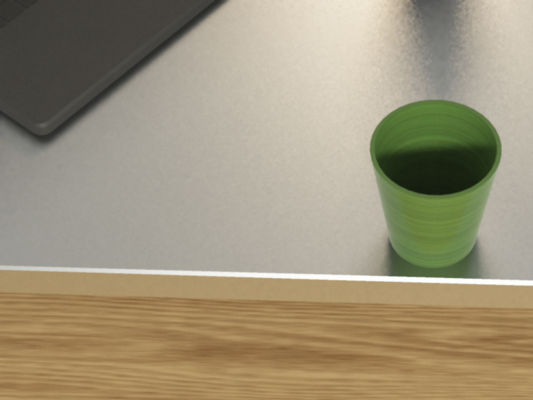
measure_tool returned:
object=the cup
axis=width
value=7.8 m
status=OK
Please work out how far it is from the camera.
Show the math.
7.8 m can't be right, so I'll go by the picture.
True size ~ 7.8 cm
Edge pixels: (379, 195), (497, 168)
Apparent size = sqrt((497 - 379)**2 + (195 - 168)**2) = 121 px
Focal length ~ 1760 px
Depth = focal length * true size / apparent size = 1760 * 7.8 / 121 = 113.5 cm
